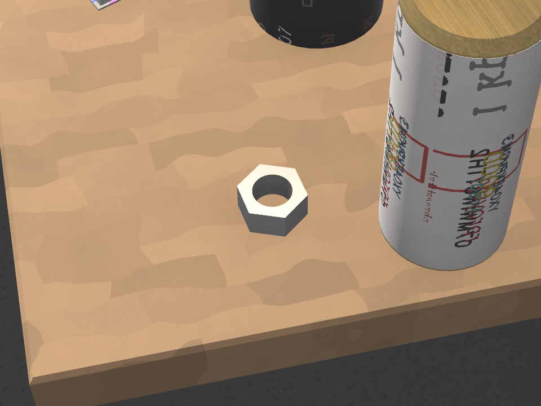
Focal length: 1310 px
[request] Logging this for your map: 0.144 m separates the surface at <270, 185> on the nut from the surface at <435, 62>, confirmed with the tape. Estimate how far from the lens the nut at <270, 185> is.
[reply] That's 0.591 m.
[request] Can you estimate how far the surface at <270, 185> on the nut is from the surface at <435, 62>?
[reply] From what you told me, 0.144 m.
